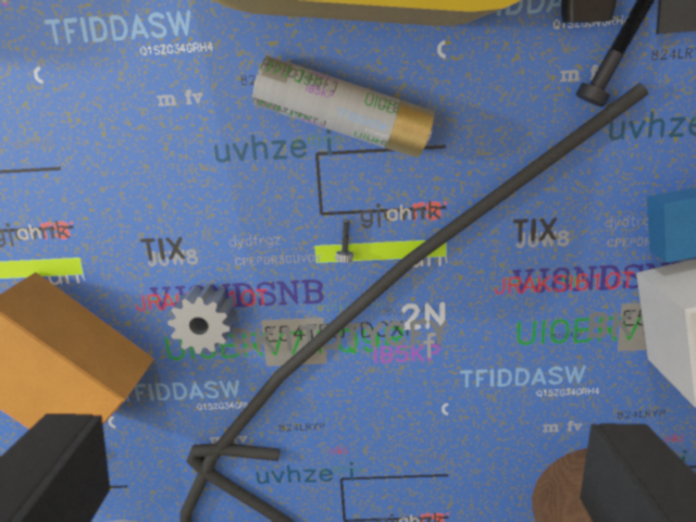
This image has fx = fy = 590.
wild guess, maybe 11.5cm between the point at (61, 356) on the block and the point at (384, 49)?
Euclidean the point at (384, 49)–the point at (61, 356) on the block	16.9cm.
